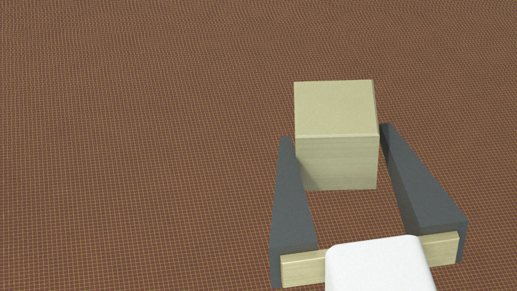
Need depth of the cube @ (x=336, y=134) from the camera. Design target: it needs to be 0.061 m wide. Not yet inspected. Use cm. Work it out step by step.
True span ~ 4.9 cm
Endpoints: (295, 136), (379, 134)
Apparent span = sqrt((379 - 295)**2 + (136 - 134)**2) = 84 px
Focal length ~ 900 px
Depth = focal length * true span / apparent span = 900 * 4.9 / 84 = 52.5 cm
